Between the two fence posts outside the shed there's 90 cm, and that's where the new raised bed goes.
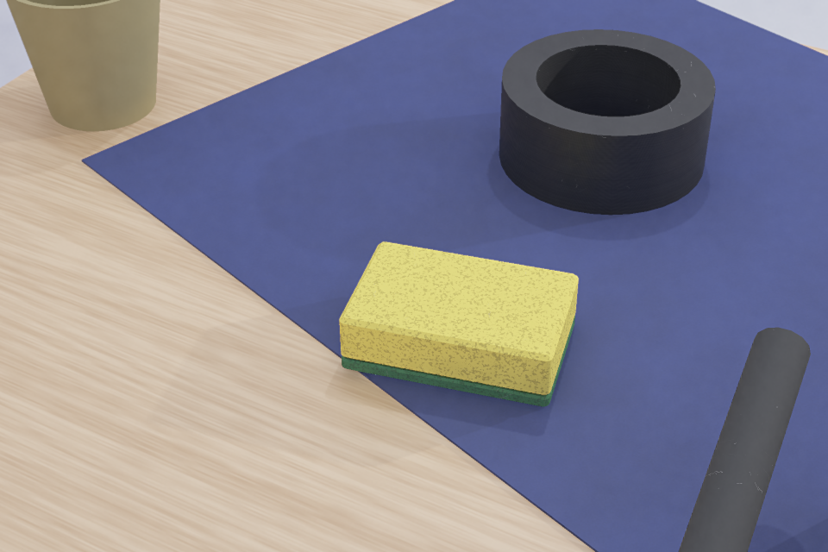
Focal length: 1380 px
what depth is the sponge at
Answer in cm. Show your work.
True size ≈ 9.8 cm
Edge pixels: (350, 300), (567, 342)
Size in pixels = √((567 − 350)² + (342 − 300)²) = 221 px
Depth = focal length × true size ÷ size in pixels = 1380 × 9.8 ÷ 221 = 61.2 cm
